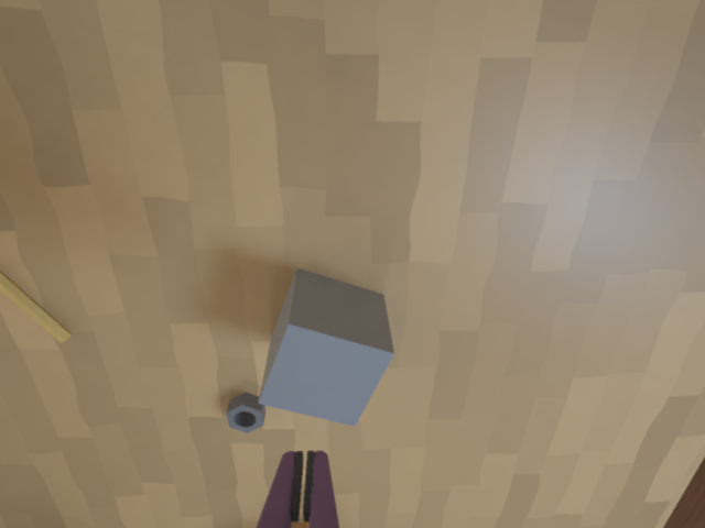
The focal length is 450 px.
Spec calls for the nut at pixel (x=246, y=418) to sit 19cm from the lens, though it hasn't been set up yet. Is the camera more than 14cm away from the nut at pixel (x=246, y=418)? Yes
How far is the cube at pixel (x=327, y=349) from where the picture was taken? 15cm
